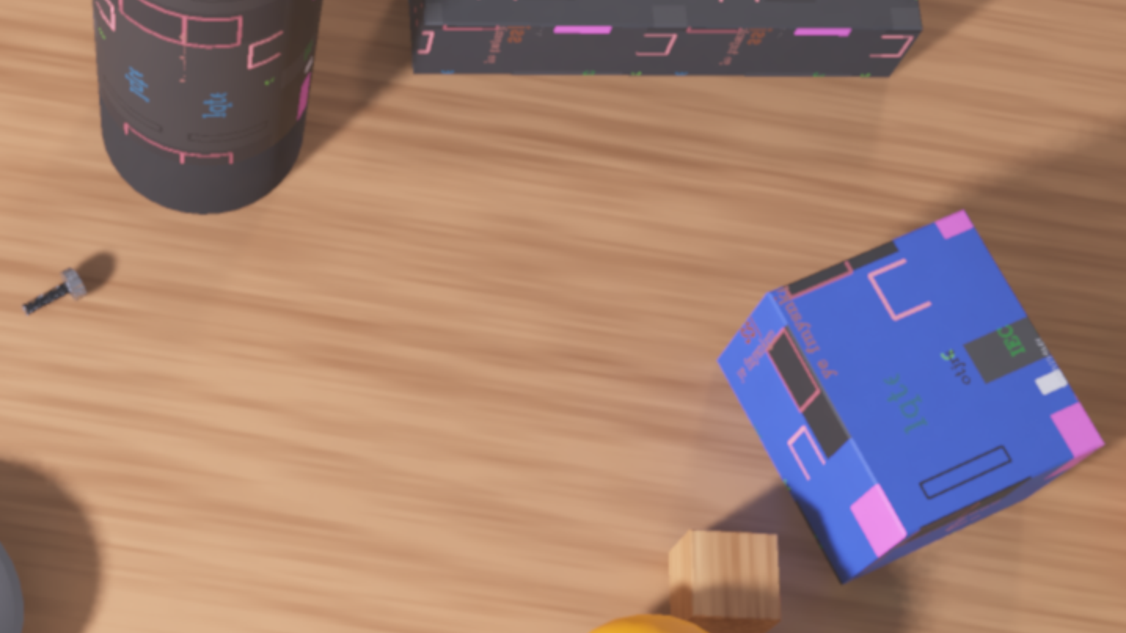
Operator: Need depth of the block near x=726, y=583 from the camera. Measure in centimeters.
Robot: 65.6 centimeters
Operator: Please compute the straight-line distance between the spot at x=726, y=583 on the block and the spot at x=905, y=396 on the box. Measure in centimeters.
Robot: 8.6 centimeters
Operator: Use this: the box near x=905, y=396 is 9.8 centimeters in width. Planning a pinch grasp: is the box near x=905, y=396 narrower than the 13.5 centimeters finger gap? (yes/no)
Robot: yes
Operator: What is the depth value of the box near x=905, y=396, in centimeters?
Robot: 64.5 centimeters
